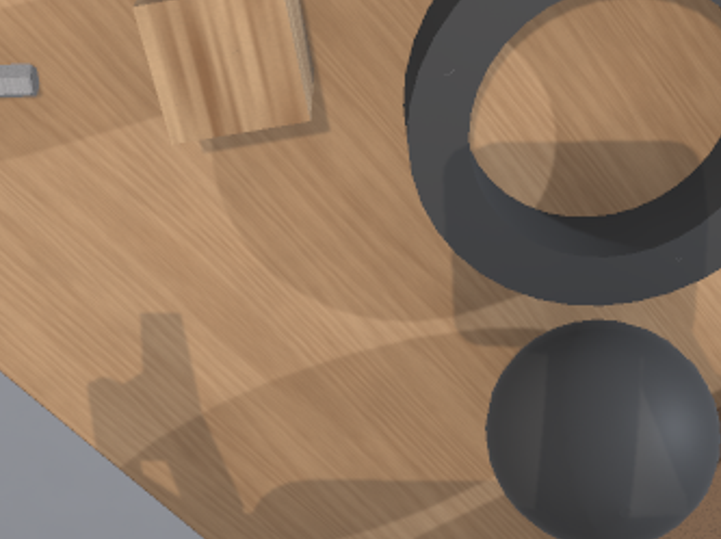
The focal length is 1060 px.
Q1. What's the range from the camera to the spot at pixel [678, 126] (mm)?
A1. 302 mm

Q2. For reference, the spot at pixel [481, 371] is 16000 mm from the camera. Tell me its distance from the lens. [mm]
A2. It looks closer to 344 mm, so I'd double-check that 16000 mm.

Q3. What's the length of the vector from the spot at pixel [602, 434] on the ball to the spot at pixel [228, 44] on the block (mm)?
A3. 140 mm

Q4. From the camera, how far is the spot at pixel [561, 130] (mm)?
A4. 302 mm

